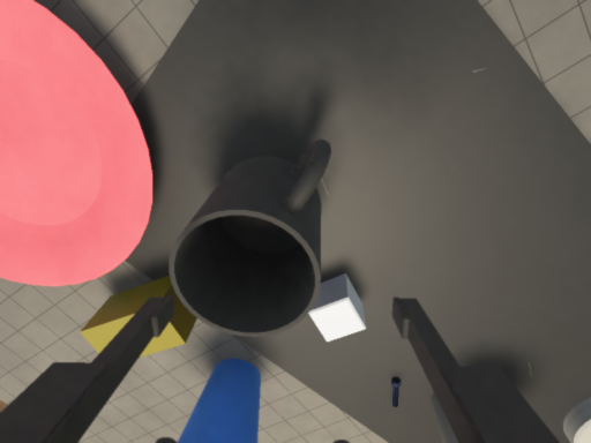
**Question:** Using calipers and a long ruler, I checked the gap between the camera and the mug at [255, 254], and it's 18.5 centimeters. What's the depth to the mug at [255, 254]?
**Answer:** 18.5 centimeters.

